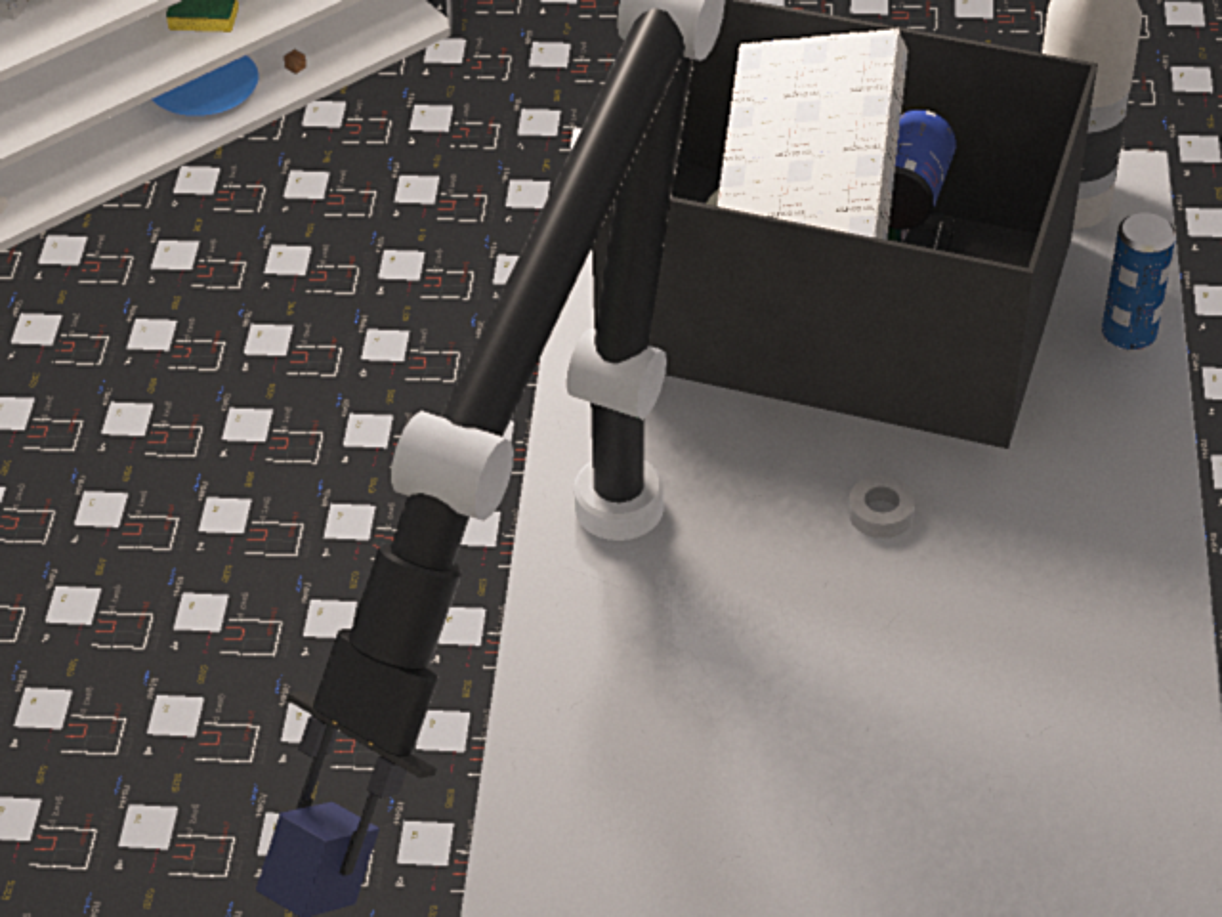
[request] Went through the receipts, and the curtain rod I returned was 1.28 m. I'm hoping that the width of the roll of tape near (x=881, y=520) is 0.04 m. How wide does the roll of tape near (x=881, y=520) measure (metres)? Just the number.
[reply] 0.06
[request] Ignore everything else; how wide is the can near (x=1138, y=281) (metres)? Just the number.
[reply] 0.05
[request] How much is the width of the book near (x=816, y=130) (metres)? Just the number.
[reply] 0.16
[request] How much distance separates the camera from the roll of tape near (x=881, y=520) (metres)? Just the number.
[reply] 2.31
